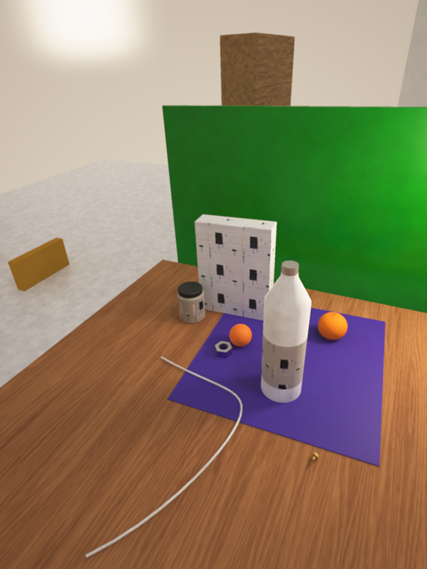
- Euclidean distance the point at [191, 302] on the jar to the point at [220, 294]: 9.3 cm
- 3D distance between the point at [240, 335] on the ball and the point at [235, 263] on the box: 19.1 cm
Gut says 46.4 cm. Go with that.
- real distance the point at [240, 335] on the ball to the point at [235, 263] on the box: 19.1 cm
